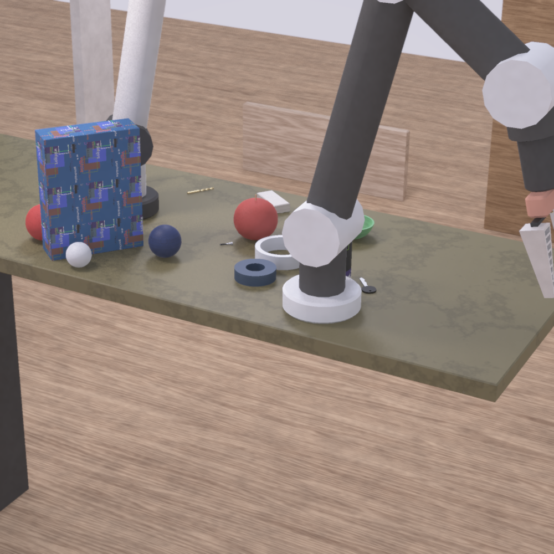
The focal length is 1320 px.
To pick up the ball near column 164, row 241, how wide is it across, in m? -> 0.06
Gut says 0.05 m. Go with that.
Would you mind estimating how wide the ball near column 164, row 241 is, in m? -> 0.06
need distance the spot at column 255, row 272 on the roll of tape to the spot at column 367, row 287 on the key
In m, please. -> 0.18
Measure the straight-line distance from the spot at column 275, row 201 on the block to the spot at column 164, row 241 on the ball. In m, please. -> 0.31
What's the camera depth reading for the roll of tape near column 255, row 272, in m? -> 2.17
